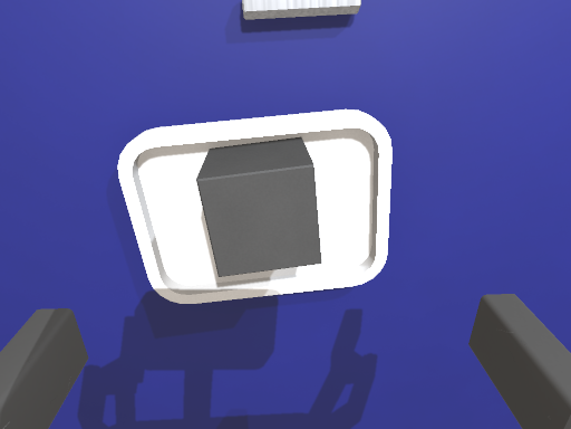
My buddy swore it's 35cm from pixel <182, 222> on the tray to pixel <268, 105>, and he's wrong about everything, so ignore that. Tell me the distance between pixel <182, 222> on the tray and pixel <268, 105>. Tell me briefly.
Straight-line distance, pixel <182, 222> on the tray to pixel <268, 105>: 6.3cm.
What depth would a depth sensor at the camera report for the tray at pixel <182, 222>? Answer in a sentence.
The camera is separated from the tray at pixel <182, 222> by 16.4cm.
